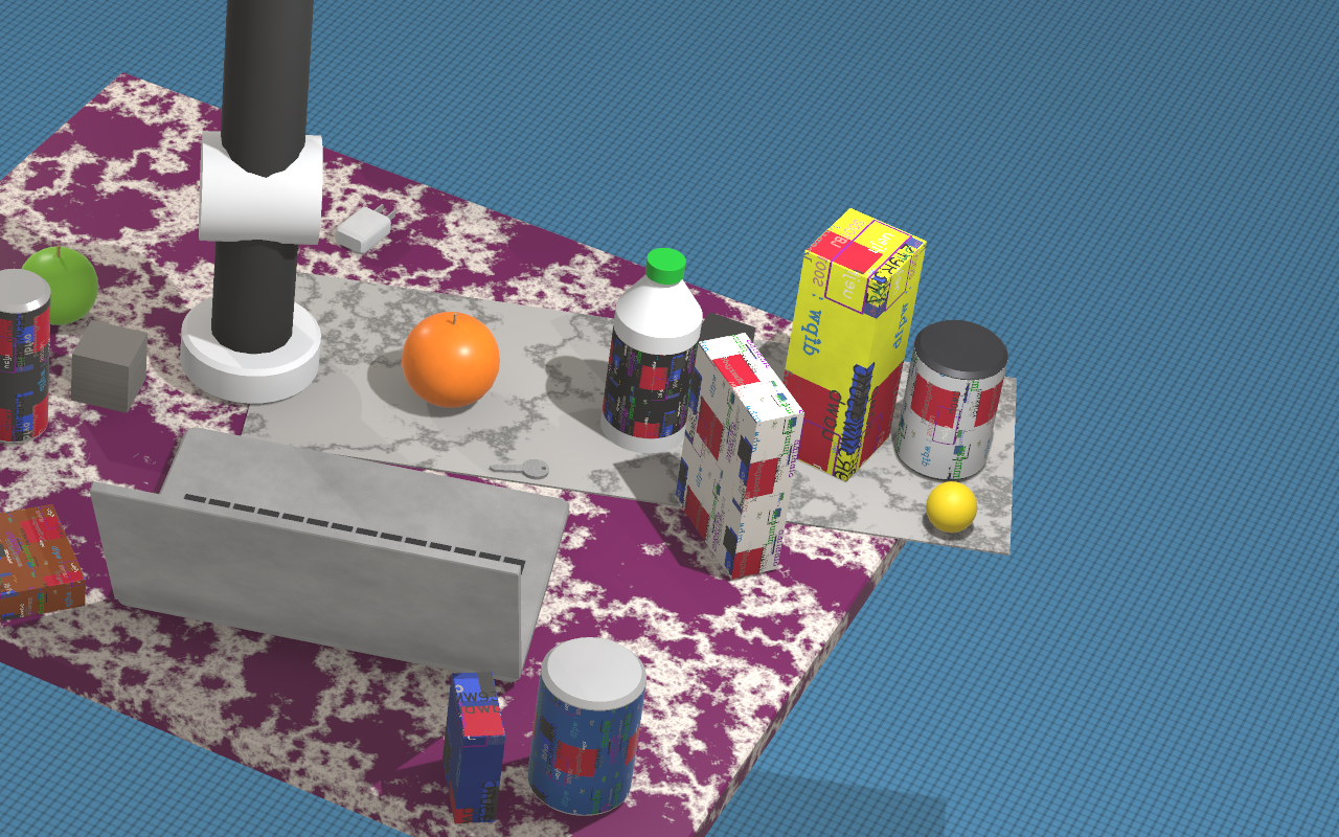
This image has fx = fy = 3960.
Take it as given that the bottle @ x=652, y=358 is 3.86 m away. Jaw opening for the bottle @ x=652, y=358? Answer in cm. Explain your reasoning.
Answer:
Depth: about 386.0 cm (given)
Opposite edges: (611, 344), (696, 356)
Size in the image = sqrt((696 - 611)^2 + (356 - 344)^2) = 86 px
Actual size = depth * size in the image / focal length = 386.0 * 86 / 3960 = 8.4 cm
